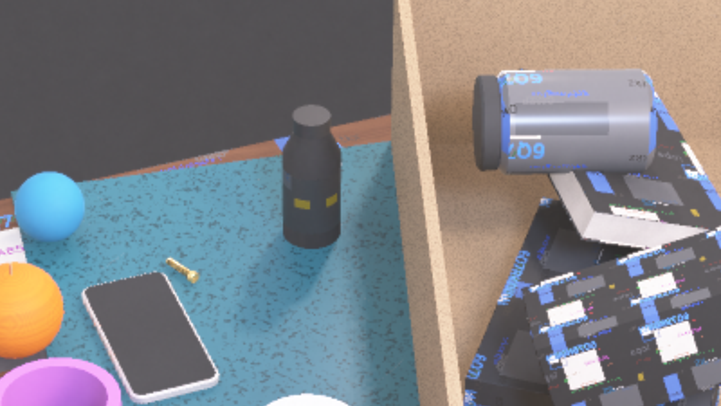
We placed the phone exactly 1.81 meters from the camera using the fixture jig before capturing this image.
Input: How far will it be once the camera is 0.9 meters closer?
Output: 0.91 meters
